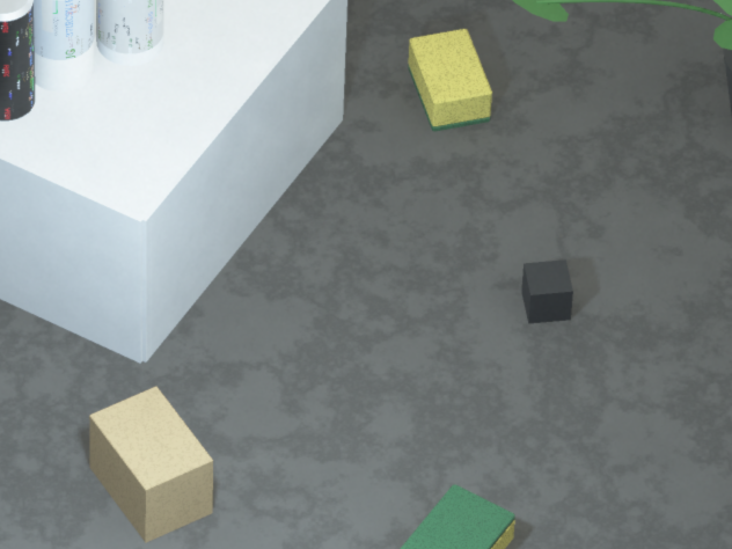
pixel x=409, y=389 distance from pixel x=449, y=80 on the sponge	35 centimetres.
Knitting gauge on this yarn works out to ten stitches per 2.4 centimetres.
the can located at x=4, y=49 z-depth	500 centimetres.
